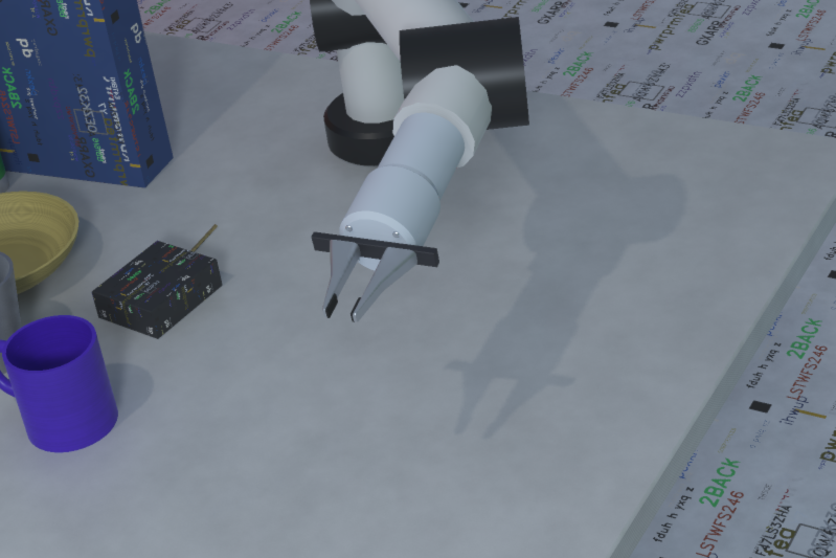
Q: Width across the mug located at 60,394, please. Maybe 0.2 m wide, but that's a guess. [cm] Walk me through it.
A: Distance from the camera ≈ 128.4 cm
Edge pixels: (18, 404), (104, 363)
Size in the image = sqrt((104 - 18)^2 + (404 - 363)^2) = 95 px
Focal length ≈ 1720 px
Physical size = distance from the camera * size in the image / focal length = 128.4 * 95 / 1720 = 7.1 cm
